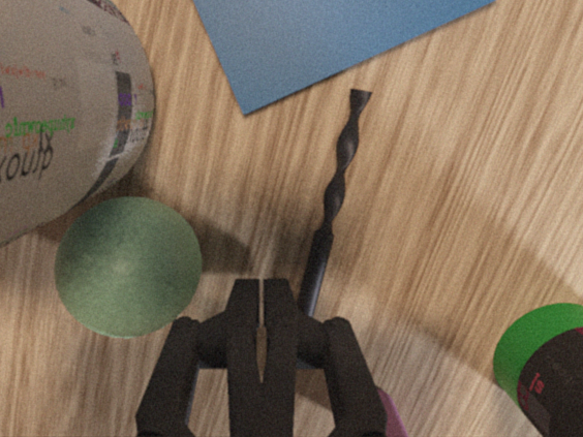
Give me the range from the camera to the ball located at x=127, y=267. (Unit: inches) about 3.7 inches
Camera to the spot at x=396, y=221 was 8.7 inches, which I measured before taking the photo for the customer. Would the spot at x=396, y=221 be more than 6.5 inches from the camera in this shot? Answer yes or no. yes
